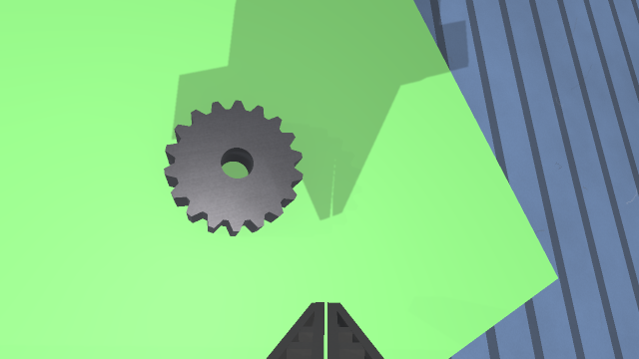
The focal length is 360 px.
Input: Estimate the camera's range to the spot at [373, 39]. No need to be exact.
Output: 7 in
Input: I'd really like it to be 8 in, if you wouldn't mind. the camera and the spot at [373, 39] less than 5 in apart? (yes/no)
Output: no
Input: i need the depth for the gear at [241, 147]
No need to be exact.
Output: 5 in
